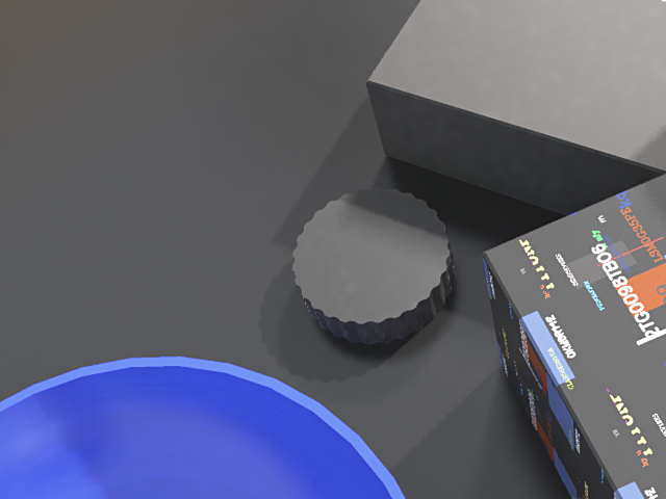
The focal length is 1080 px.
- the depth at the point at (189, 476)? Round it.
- 33cm
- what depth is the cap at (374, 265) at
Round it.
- 36cm
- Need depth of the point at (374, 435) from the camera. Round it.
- 34cm
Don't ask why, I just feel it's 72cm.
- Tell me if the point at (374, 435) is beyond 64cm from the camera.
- no
